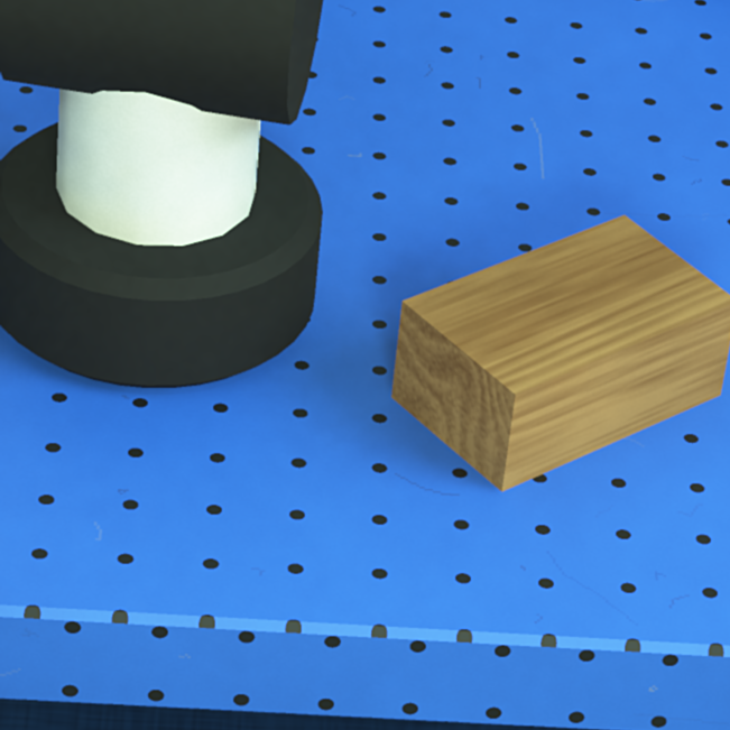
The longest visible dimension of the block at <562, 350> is 86 millimetres.
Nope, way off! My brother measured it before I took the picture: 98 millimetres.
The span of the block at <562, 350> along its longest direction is 98 millimetres.
